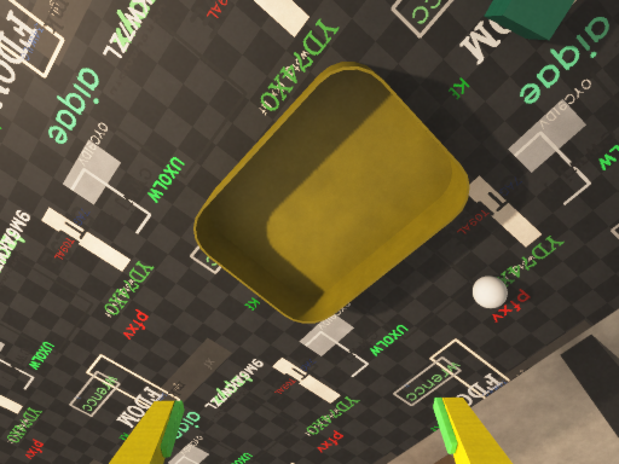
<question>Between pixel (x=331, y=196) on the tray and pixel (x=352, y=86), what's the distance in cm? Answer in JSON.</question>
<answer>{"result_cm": 9.6}</answer>
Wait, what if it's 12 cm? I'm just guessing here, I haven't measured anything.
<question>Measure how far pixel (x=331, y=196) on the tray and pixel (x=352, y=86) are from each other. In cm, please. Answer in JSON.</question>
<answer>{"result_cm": 9.6}</answer>
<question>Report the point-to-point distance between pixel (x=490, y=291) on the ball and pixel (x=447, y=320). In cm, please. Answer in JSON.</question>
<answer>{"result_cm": 6.7}</answer>
